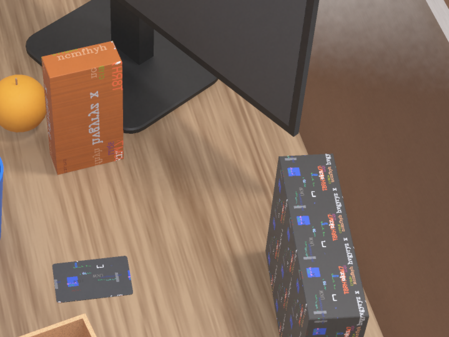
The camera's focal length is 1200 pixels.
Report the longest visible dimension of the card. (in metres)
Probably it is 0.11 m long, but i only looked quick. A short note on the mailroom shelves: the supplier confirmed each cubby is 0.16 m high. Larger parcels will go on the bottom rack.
The span of the card along its longest direction is 0.08 m.
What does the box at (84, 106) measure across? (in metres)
The width across the box at (84, 106) works out to 0.09 m.
